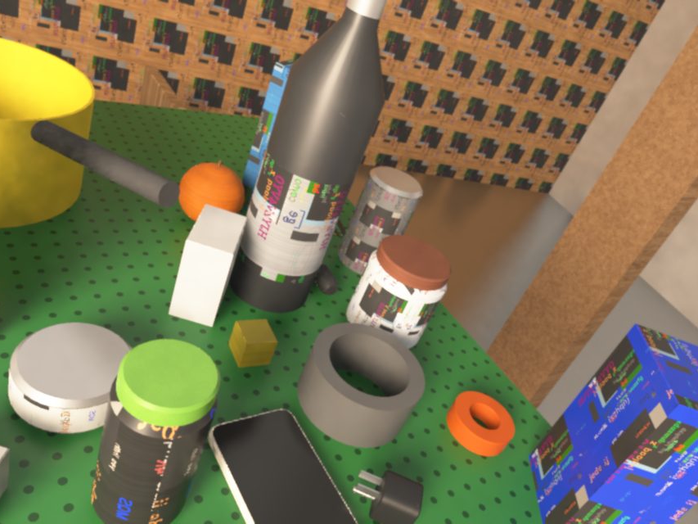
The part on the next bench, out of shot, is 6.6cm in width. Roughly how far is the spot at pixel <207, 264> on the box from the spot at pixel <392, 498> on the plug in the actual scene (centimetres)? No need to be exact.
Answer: 25cm.
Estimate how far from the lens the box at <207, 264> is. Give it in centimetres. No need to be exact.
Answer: 52cm.
